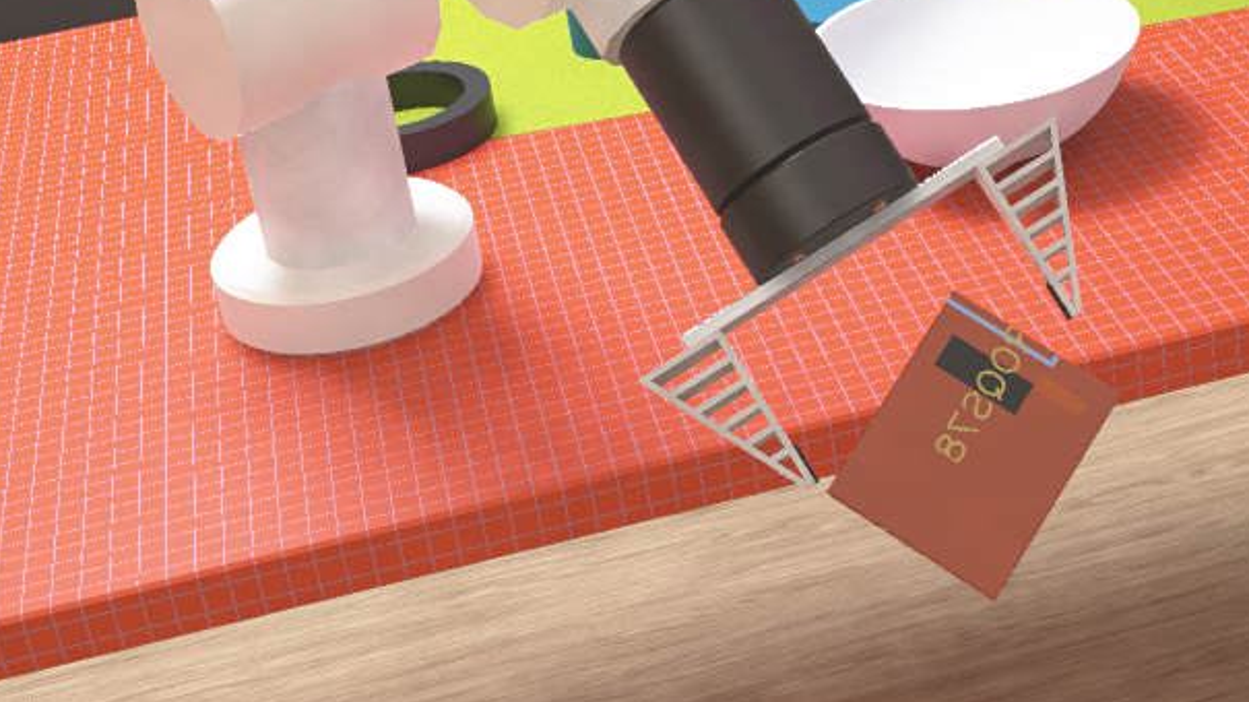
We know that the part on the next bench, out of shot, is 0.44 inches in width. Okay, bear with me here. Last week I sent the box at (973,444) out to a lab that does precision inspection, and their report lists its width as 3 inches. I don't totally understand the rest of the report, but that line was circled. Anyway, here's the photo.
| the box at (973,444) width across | 3 inches |
